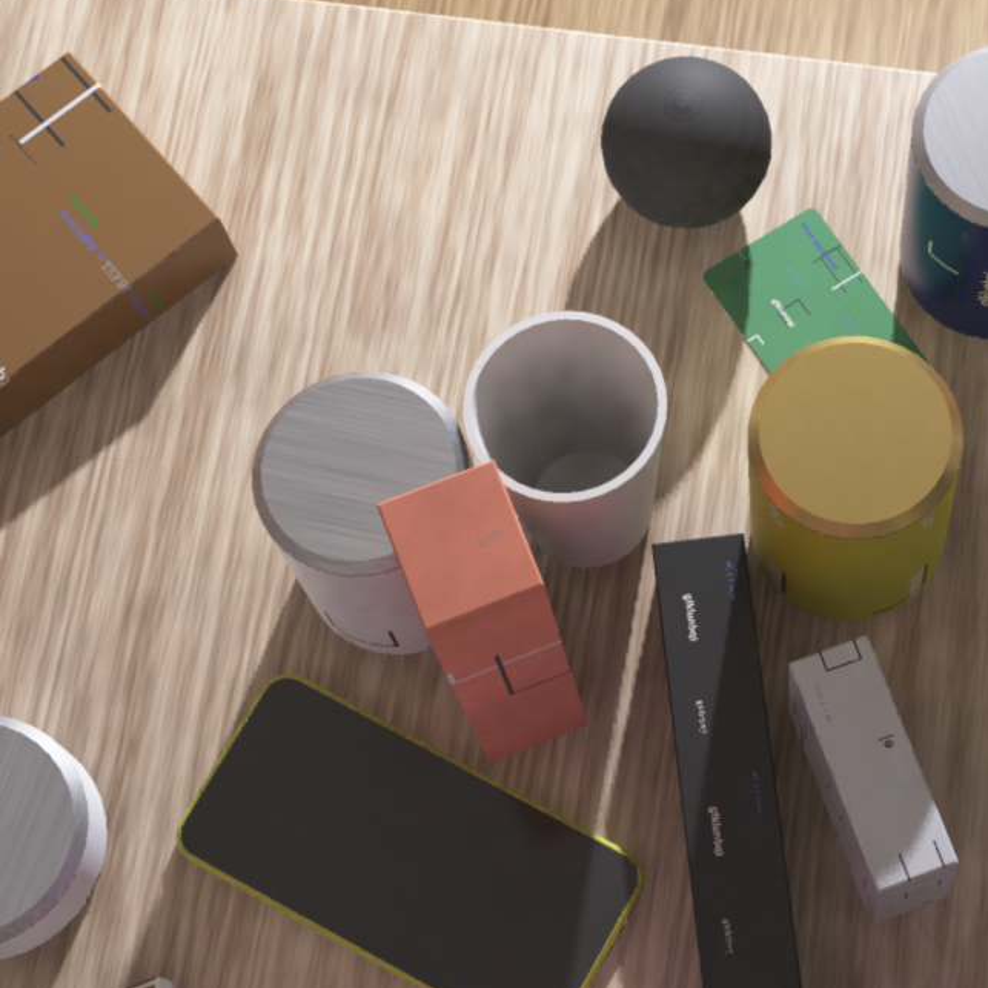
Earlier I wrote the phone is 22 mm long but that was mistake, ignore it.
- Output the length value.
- 162 mm
